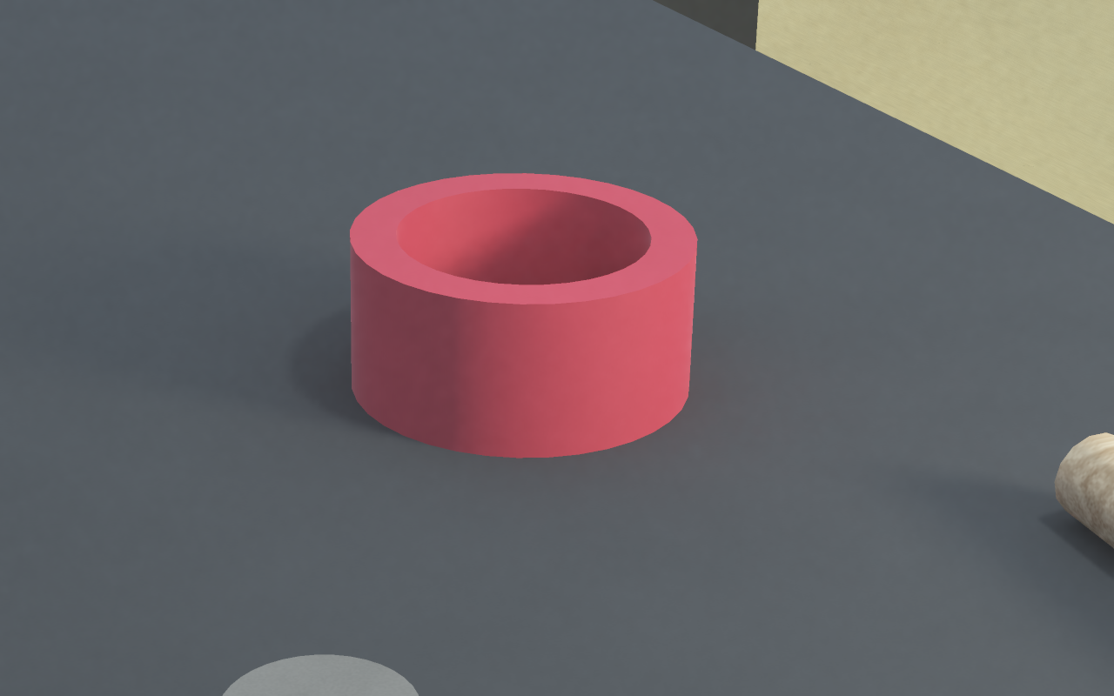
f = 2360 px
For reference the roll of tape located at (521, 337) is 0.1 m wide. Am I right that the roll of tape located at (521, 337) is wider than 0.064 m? yes
